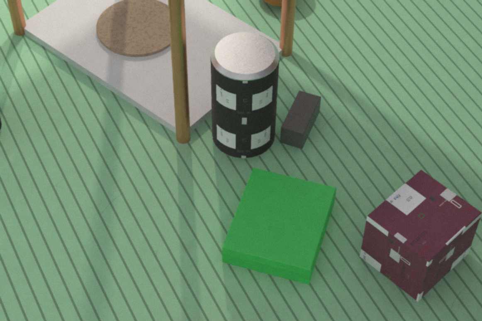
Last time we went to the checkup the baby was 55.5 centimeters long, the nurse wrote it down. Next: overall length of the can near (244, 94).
The overall length of the can near (244, 94) works out to 13.2 centimeters.

